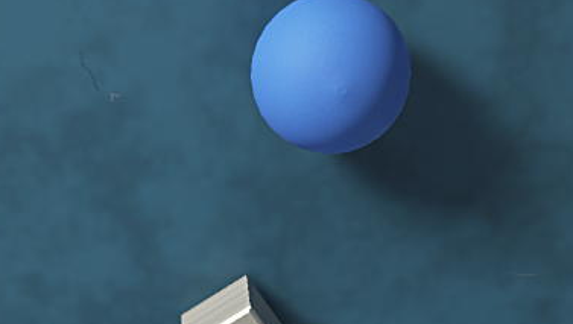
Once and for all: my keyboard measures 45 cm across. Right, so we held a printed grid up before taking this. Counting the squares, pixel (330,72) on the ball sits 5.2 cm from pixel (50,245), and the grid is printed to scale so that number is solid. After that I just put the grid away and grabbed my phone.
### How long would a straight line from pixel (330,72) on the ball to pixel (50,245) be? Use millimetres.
52 mm

